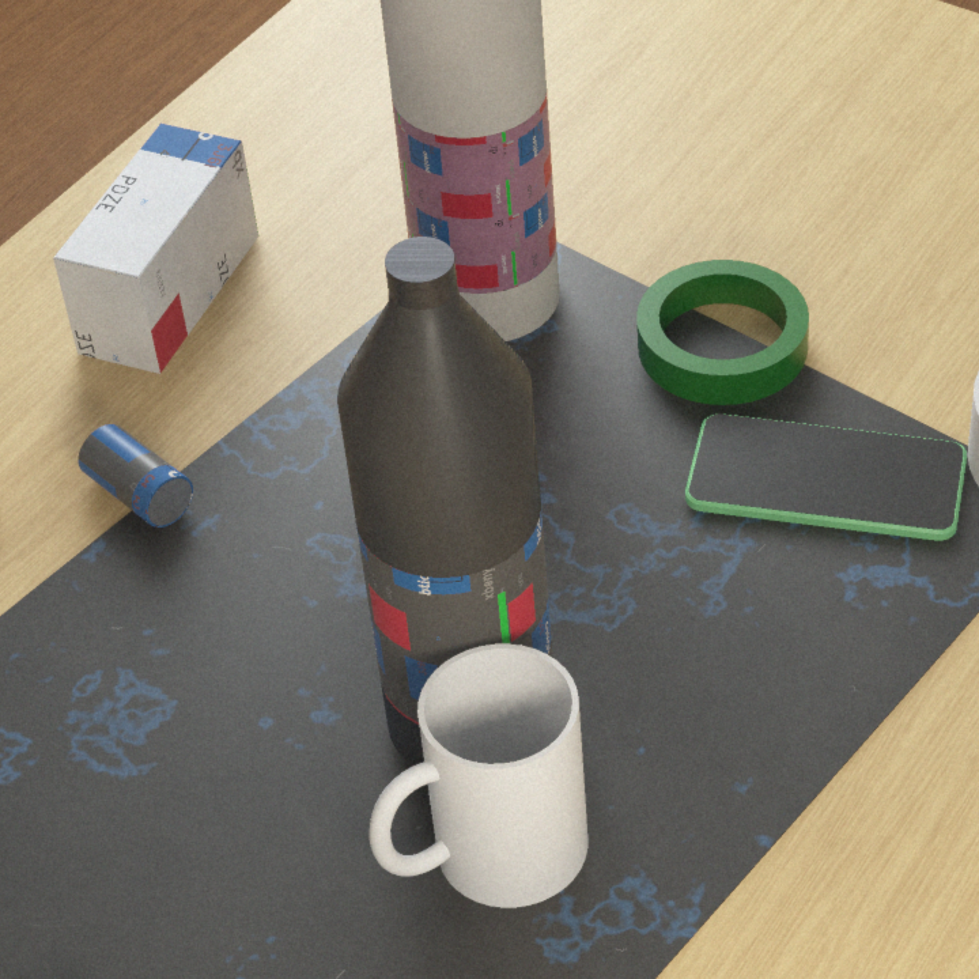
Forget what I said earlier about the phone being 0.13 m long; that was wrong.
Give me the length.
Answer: 0.152 m
